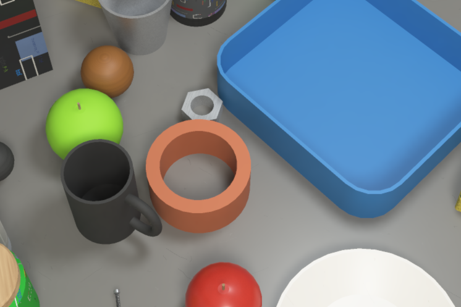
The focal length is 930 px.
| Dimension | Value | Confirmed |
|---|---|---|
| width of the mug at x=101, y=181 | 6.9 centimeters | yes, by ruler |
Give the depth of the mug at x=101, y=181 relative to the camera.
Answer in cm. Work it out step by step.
Actual size = 6.9 cm (given)
Opposite edges: (71, 211), (135, 181)
Apparent size = sqrt((135 - 71)^2 + (211 - 181)^2) = 71 px
Distance = focal length * actual size / apparent size = 930 * 6.9 / 71 = 90.4 cm
